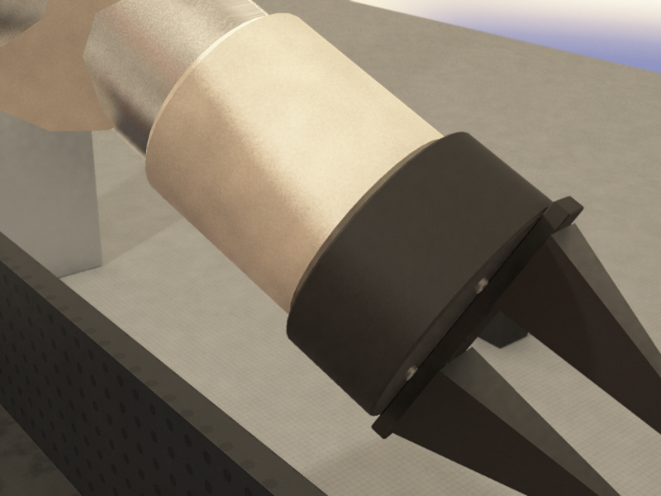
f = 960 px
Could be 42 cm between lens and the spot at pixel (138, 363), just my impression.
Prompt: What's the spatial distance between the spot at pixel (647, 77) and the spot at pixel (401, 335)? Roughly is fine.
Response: 432 cm

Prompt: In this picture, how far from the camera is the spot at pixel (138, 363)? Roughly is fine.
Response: 55 cm

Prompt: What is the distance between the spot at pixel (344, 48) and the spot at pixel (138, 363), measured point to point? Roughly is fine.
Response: 423 cm

